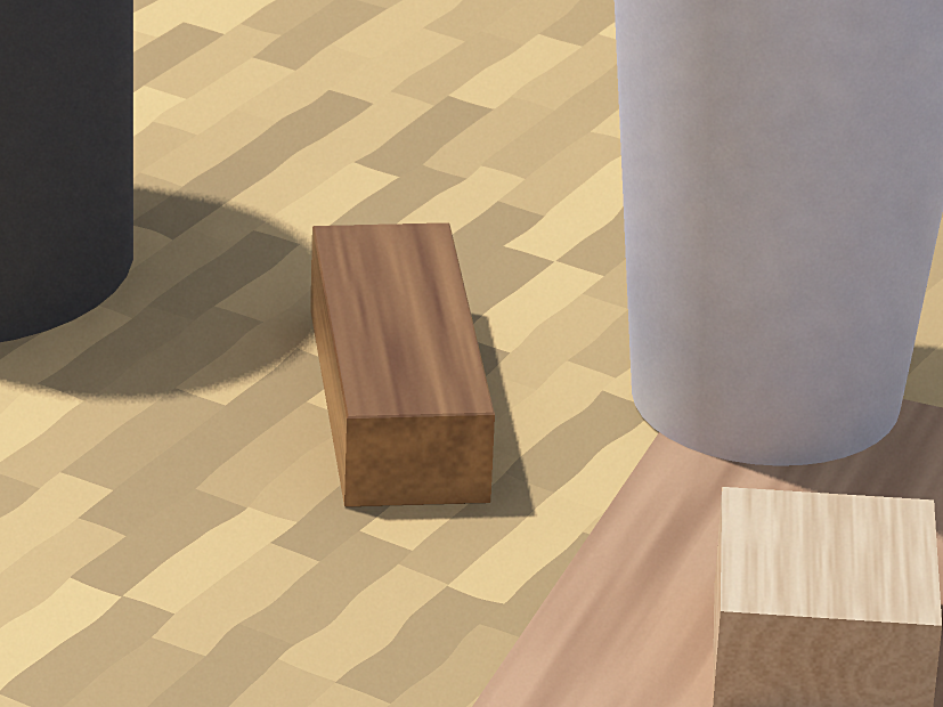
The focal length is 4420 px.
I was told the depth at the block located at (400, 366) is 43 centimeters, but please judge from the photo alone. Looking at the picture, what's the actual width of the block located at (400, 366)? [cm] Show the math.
Depth: about 81.4 cm
Edges: (323, 377), (479, 350)
Size in pixels = sqrt((479 - 323)^2 + (377 - 350)^2) = 158 px
True size = depth * size in pixels / focal length = 81.4 * 158 / 4420 = 2.9 cm
